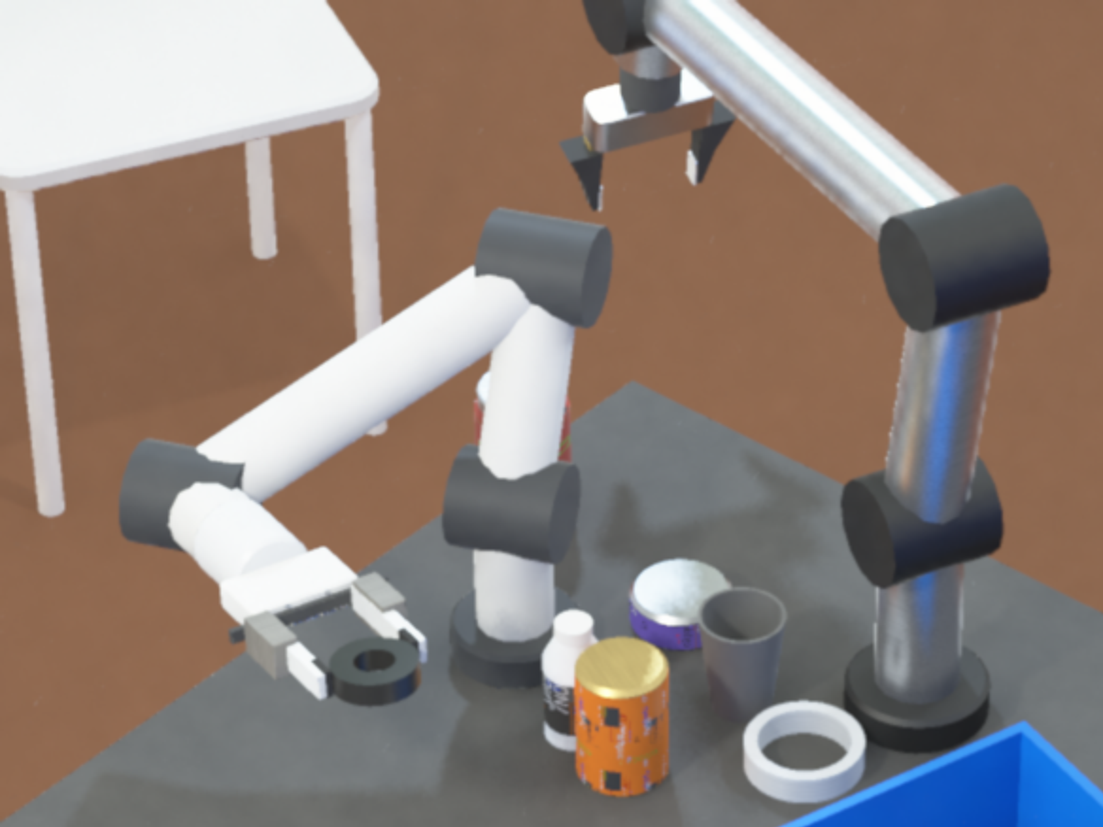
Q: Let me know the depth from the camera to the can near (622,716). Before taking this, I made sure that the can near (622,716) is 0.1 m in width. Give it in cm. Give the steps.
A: True span ~ 10.0 cm, as given
Edges: (576, 717), (667, 717)
Apparent span = 667 - 576 = 91 px
Focal length ~ 4980 px
Distance from the camera = focal length * true span / apparent span = 4980 * 10.0 / 91 = 547.3 cm
